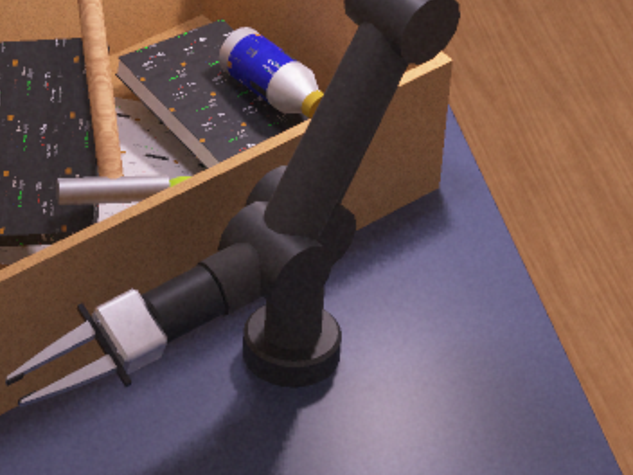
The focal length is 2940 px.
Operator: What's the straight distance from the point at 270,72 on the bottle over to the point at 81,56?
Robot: 0.2 metres
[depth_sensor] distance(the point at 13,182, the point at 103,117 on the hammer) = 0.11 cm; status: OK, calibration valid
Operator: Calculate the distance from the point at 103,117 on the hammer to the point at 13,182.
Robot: Roughly 0.11 metres. The 0.11 cm figure must have the wrong number or unit.
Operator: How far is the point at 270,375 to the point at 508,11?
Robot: 1.71 metres
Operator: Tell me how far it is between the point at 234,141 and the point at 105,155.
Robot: 0.2 metres
